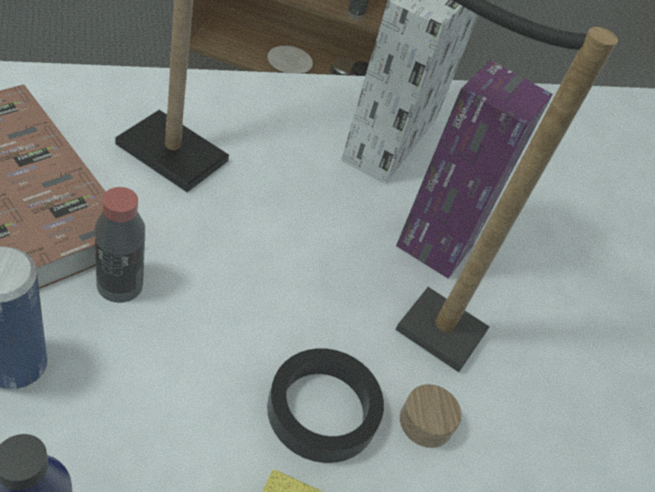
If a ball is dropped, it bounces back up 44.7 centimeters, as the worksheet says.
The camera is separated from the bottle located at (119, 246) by 68.1 centimeters.
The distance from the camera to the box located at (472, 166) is 74.5 centimeters.
